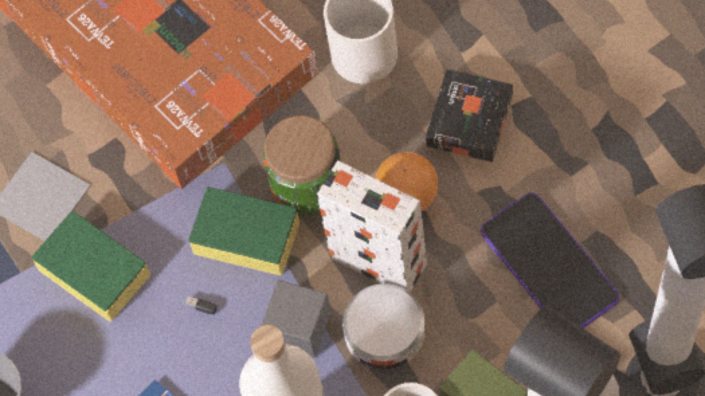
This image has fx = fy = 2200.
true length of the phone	0.15 m
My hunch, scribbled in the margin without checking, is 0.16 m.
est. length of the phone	0.15 m
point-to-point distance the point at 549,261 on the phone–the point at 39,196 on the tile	0.56 m
